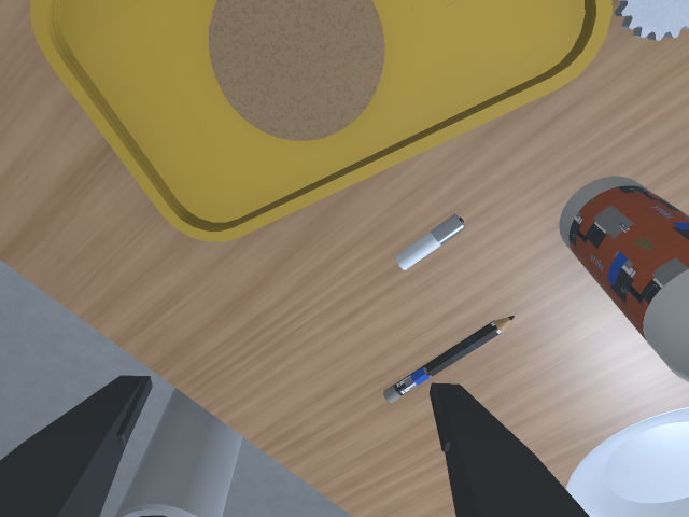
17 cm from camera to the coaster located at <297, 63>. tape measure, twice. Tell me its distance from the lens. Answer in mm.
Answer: 170 mm
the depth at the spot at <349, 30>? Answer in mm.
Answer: 164 mm
